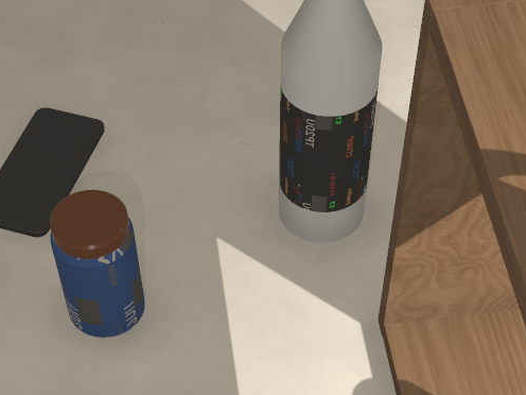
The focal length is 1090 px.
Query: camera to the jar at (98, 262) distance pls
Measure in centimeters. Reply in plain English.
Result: 82.2 cm.
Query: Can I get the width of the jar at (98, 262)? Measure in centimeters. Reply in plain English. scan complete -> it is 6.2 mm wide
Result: Roughly 6.2 cm. The 6.2 mm figure must have the wrong number or unit.
